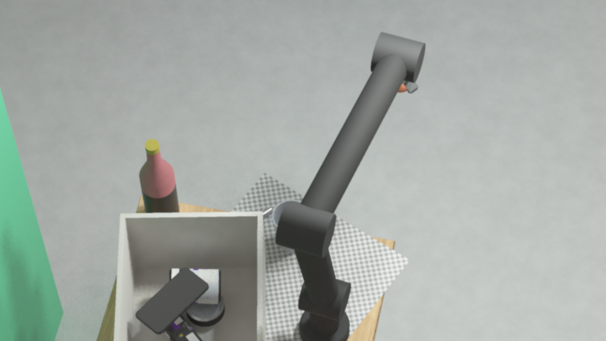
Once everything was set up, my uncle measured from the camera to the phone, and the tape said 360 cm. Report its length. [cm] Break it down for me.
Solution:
Depth = 360.0 cm (given)
Edge pixels: (146, 325), (198, 276)
Size in the image = √((198 - 146)² + (325 - 276)²) = 71 px
Focal length ≈ 1690 px
Real size = depth · size in the image / focal length = 360.0 · 71 / 1690 = 15.1 cm
